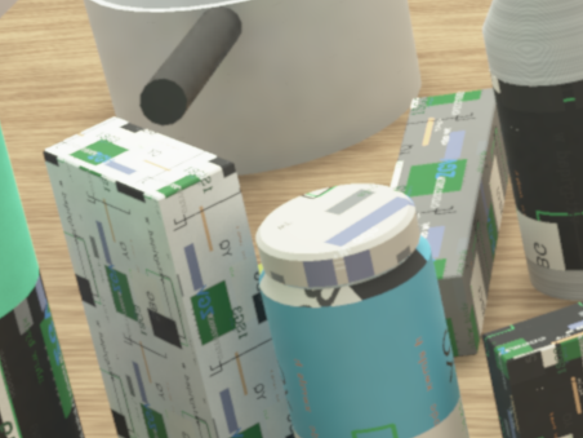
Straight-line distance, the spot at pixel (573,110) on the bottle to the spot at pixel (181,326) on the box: 23.6 cm.
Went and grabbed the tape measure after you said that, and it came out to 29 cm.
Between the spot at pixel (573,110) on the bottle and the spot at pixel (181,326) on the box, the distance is 29 cm.
